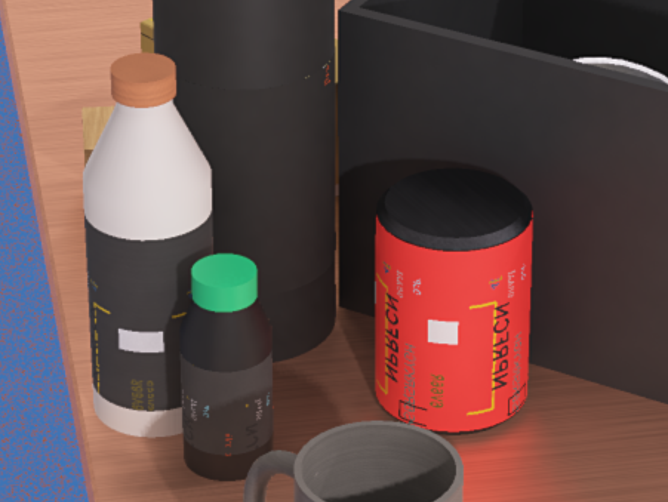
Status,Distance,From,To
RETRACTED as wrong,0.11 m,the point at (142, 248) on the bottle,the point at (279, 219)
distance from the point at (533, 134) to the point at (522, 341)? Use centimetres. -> 10 centimetres
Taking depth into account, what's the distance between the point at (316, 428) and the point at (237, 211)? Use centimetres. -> 11 centimetres
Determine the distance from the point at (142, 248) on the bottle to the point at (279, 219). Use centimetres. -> 9 centimetres
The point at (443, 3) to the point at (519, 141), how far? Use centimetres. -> 13 centimetres
